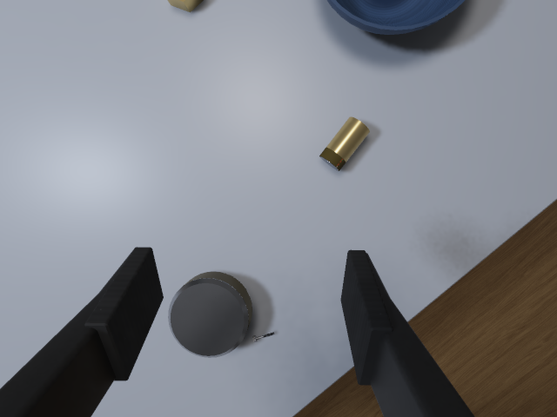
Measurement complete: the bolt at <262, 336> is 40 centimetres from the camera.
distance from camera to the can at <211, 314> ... 36.8 centimetres
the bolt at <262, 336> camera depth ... 40 centimetres
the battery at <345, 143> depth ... 35.5 centimetres
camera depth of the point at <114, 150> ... 40.2 centimetres
